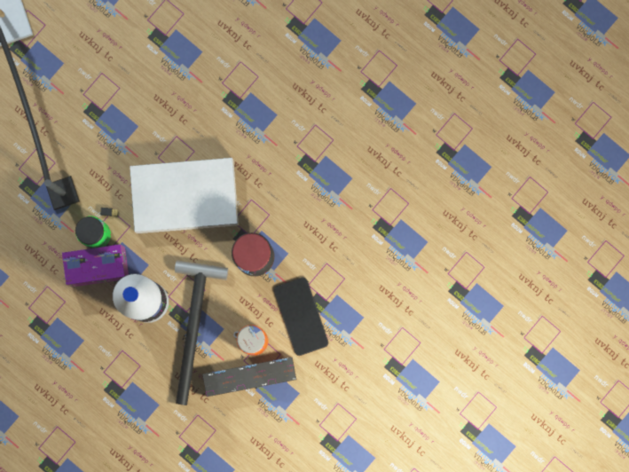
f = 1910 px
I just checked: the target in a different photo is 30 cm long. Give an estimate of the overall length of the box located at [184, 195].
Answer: 22 cm
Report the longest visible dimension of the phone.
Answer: 16 cm
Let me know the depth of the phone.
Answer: 402 cm
